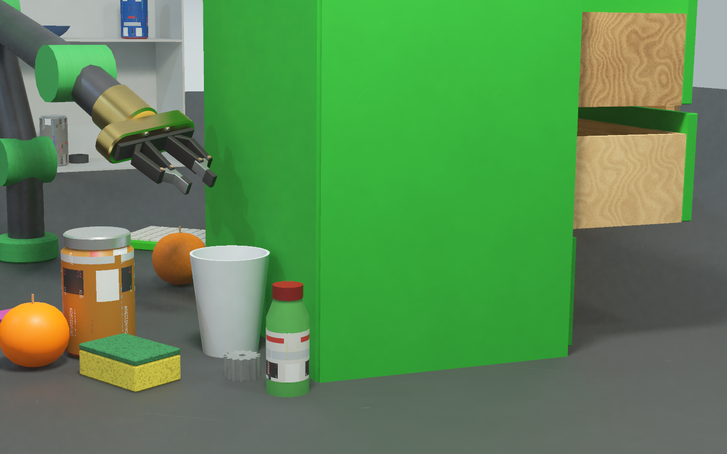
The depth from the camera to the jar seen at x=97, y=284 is 124.5 cm.
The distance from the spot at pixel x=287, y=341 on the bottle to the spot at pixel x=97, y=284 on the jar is 24 cm.
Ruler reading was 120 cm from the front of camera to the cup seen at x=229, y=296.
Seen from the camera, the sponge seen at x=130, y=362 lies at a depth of 109.9 cm.
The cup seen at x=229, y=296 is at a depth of 120 cm.
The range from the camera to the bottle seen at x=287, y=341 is 108.5 cm.
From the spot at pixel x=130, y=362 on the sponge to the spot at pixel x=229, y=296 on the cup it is 14.1 cm.
